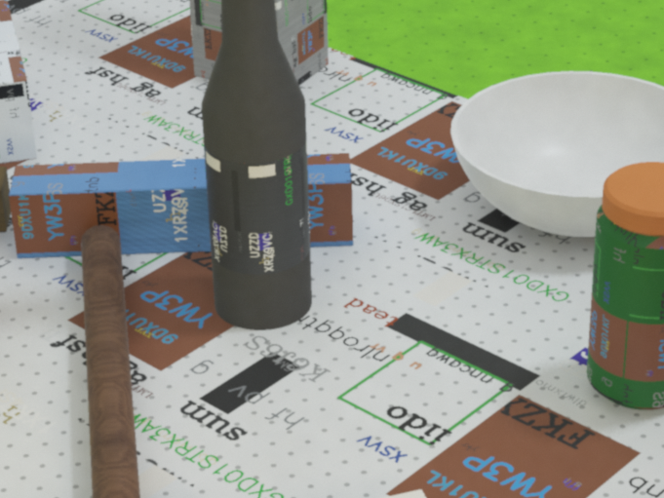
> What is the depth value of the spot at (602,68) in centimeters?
328.5 cm
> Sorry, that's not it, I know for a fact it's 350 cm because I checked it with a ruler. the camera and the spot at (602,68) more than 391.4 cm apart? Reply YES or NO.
NO
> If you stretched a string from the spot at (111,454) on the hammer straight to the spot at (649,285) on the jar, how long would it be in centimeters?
32 cm
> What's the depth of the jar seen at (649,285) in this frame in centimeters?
107.4 cm
